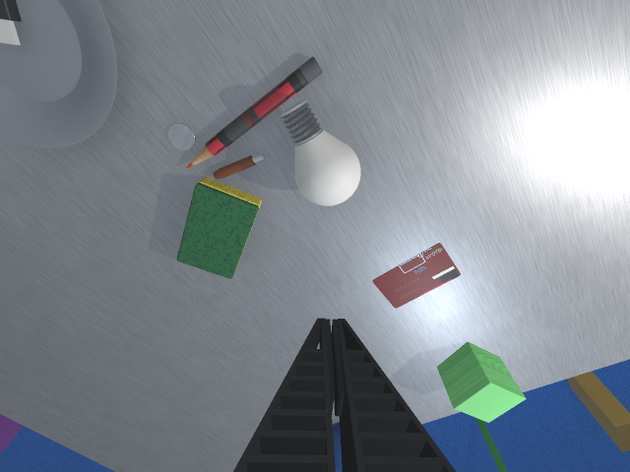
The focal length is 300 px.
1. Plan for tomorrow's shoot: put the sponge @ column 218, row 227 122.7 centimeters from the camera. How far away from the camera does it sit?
28.2 centimeters.
